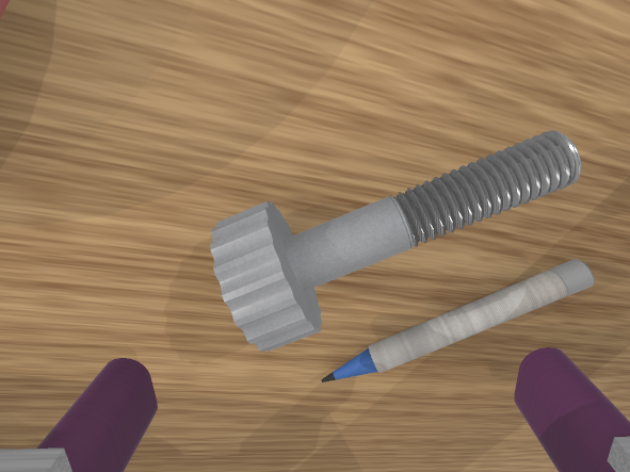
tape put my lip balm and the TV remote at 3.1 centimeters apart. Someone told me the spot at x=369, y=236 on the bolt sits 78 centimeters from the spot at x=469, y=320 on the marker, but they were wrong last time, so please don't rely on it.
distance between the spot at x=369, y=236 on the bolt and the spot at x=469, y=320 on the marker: 7 centimeters.
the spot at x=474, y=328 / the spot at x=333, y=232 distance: 8 centimeters.
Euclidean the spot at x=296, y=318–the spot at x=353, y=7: 8 centimeters.
